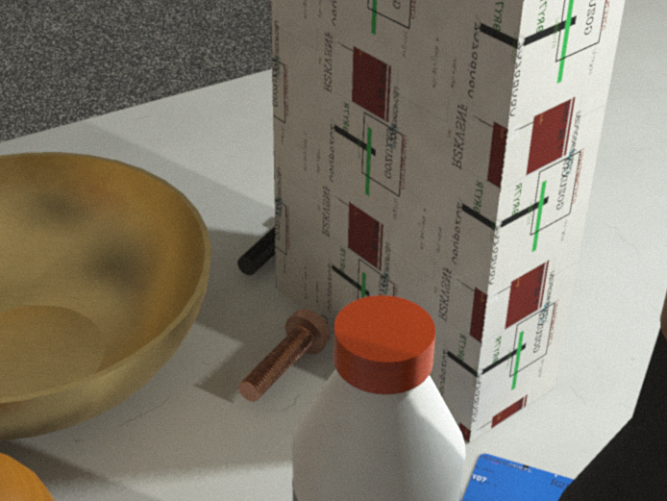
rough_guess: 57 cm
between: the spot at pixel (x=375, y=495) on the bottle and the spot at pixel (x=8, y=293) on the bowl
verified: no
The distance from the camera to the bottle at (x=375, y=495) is 34.9 cm.
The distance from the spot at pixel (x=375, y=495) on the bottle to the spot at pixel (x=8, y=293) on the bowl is 31.6 cm.
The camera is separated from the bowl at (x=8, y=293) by 59.8 cm.
